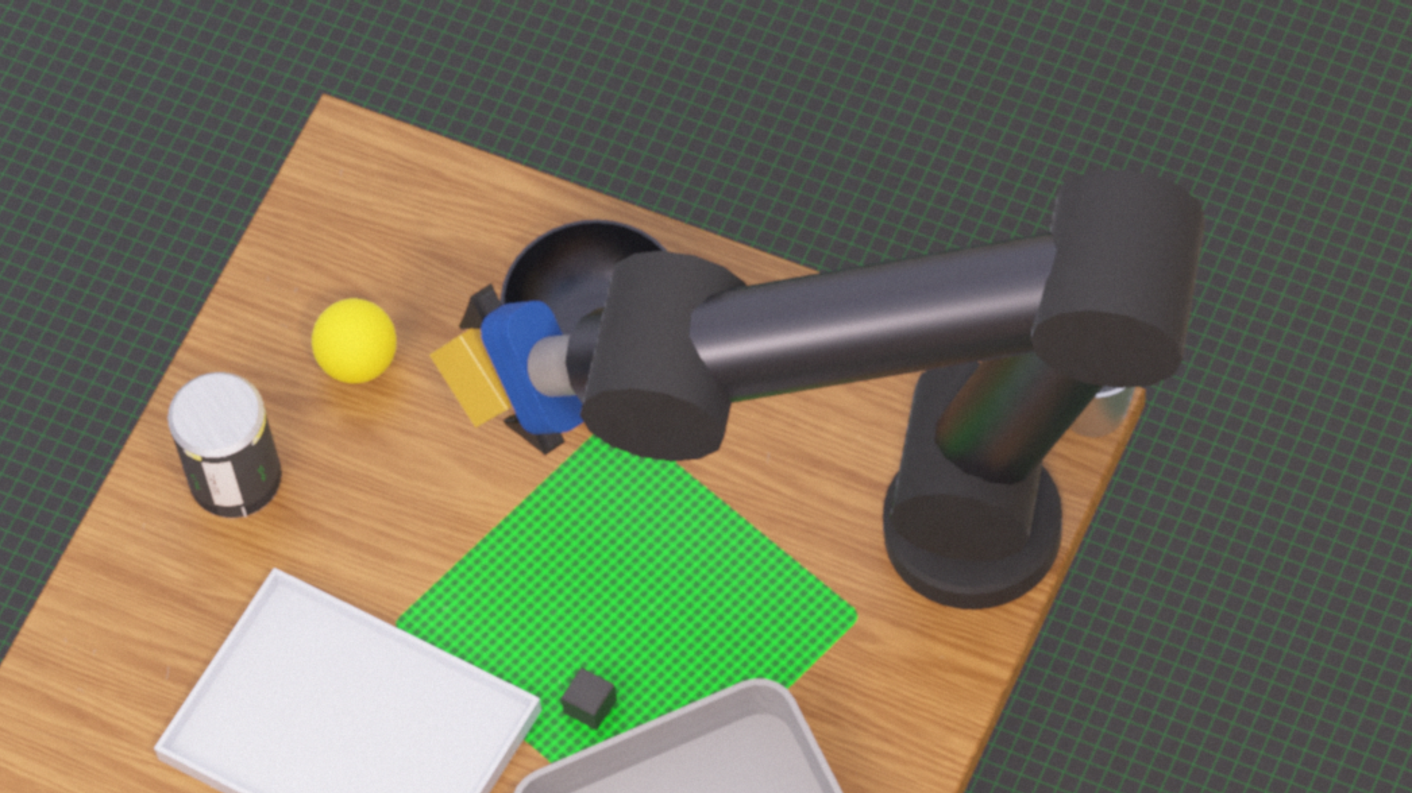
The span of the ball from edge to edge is 0.07 m.
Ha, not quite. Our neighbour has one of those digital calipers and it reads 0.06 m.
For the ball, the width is 0.06 m.
